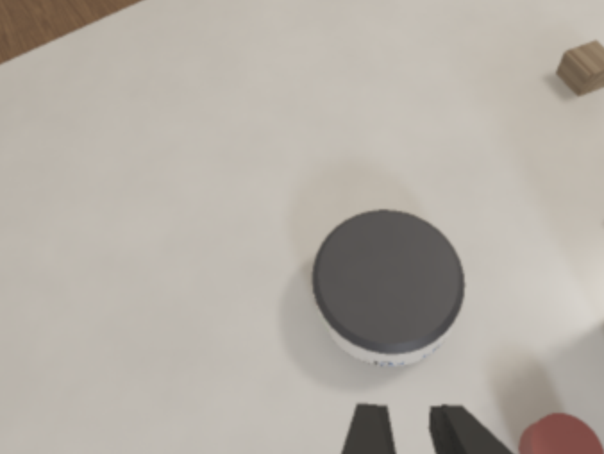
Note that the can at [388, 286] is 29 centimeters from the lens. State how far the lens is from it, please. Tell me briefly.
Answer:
29 centimeters from the camera.
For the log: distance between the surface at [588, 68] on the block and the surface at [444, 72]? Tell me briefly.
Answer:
It comes to 10.3 centimeters.
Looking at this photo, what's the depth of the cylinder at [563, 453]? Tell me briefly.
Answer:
25.5 centimeters from the camera.
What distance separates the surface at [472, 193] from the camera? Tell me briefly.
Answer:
The depth is 35 centimeters.
